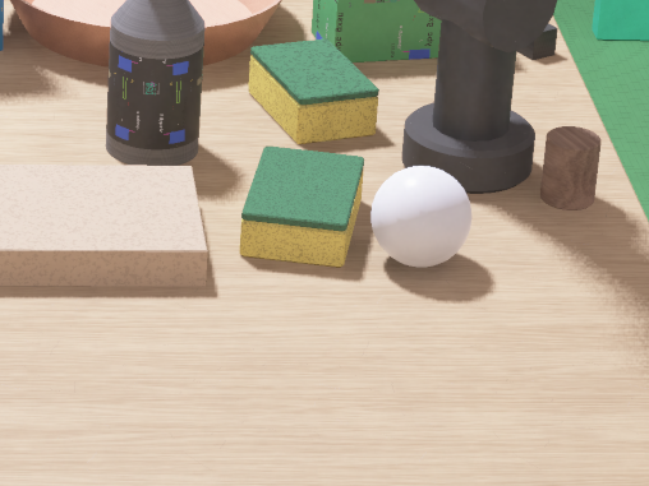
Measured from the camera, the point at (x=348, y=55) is 7.8 feet away.
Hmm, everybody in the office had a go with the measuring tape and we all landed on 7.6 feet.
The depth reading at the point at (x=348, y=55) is 7.6 feet.
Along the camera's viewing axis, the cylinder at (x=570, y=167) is 6.9 feet out.
